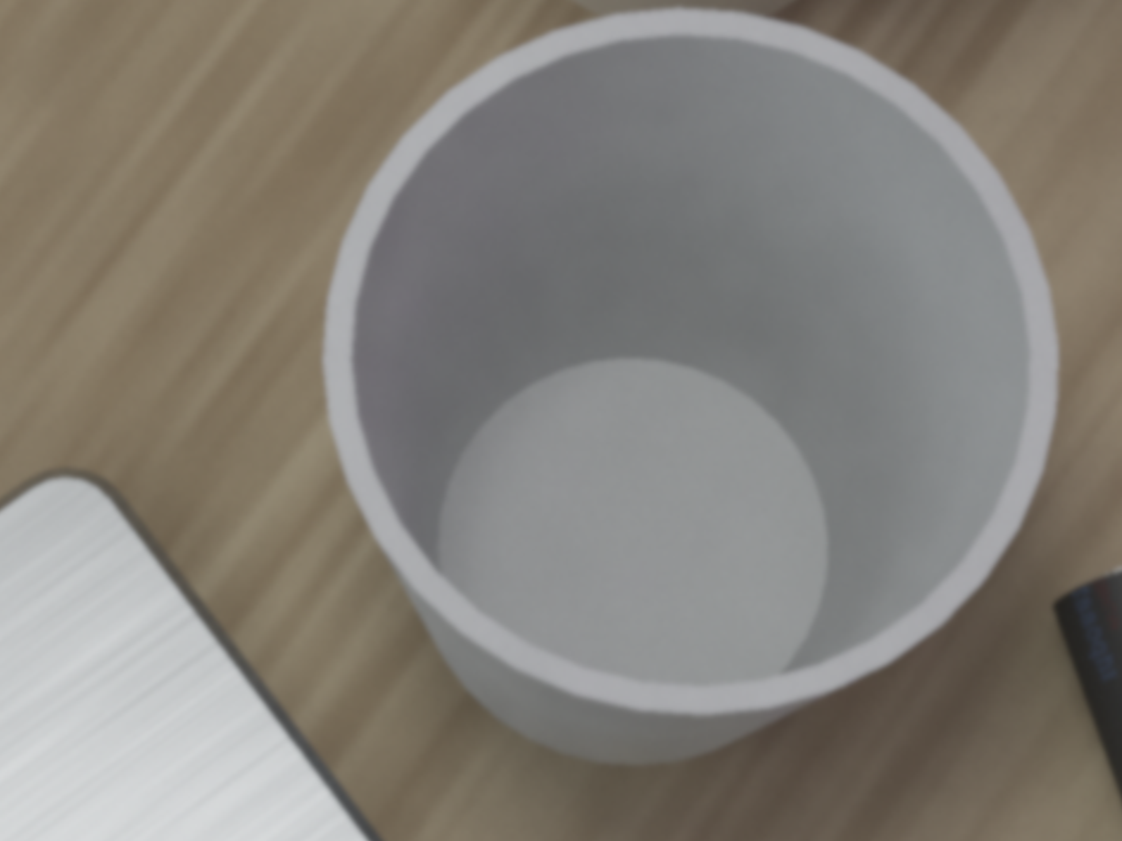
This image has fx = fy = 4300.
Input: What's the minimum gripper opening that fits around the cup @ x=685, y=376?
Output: Width-wise, the cup @ x=685, y=376 comes in at 80 mm.
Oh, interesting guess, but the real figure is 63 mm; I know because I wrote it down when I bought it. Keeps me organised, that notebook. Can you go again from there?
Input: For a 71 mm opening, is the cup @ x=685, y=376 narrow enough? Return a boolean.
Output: True
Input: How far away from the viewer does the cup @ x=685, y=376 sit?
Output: The z-distance from the camera to the cup @ x=685, y=376 is 441 mm.
